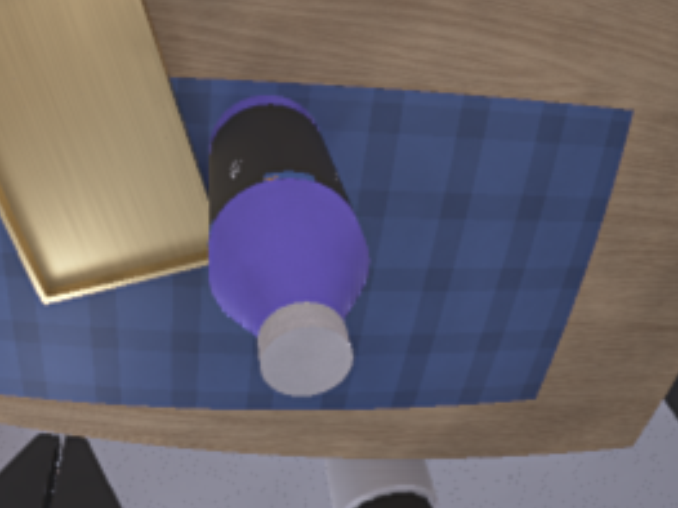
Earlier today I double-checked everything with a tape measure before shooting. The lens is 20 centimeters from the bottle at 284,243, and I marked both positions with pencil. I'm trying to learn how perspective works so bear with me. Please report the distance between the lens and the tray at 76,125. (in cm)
28.7 centimeters
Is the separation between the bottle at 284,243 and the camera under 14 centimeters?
no
